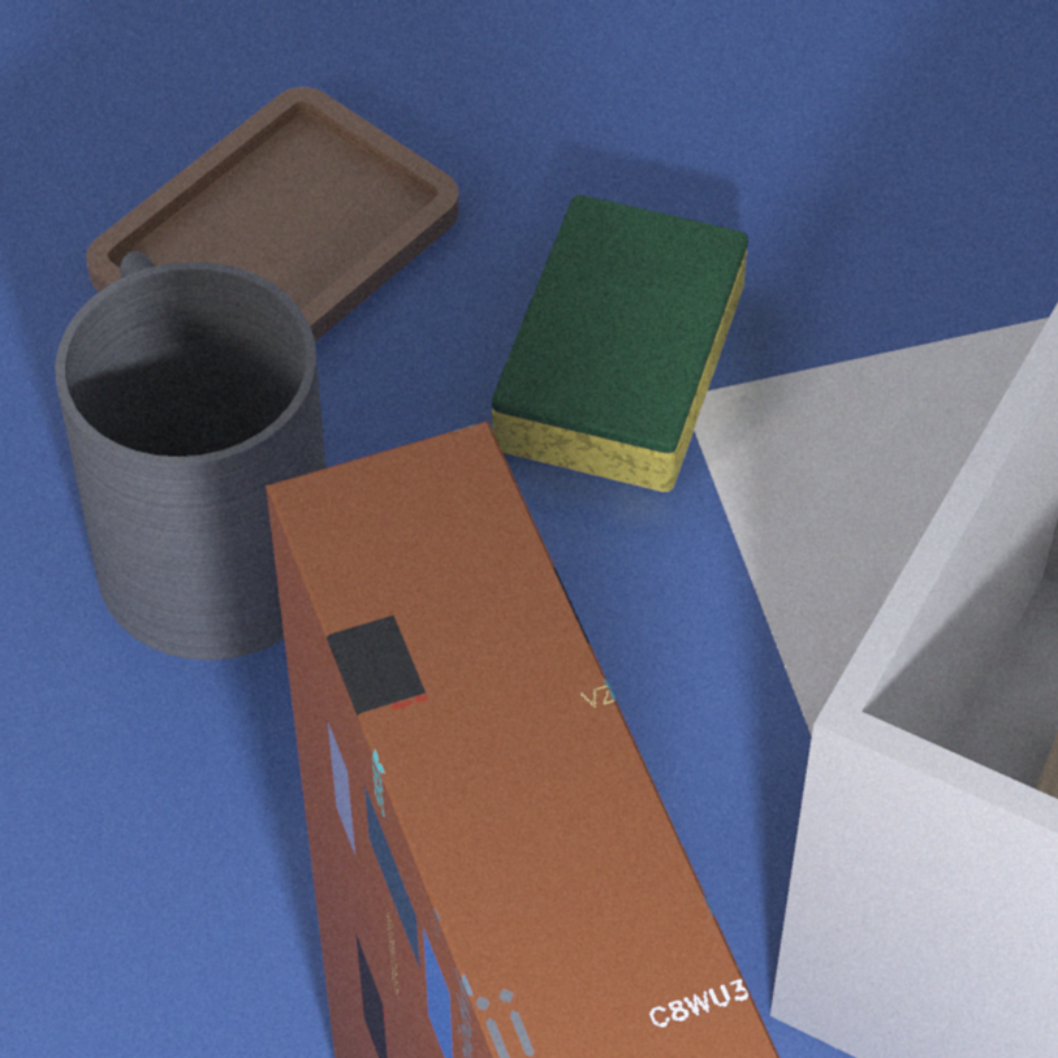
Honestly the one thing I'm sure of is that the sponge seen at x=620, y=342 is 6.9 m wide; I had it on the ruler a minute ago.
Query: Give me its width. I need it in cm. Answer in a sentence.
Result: About 6.9 centimeters, going by the photo. Is 6.9 m a typo?
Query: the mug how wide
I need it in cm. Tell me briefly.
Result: Roughly 7.9 centimeters.
